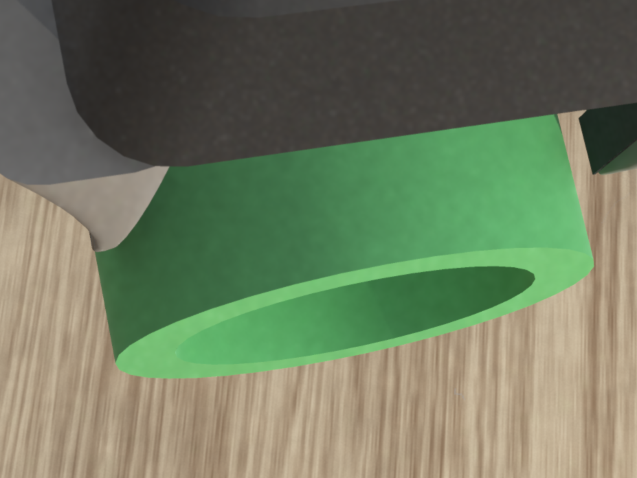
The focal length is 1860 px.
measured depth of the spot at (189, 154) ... 9.6 inches
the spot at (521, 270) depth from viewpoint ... 15.6 inches
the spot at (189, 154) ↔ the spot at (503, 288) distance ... 6.8 inches
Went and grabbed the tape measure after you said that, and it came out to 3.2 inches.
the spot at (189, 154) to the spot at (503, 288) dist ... 3.2 inches
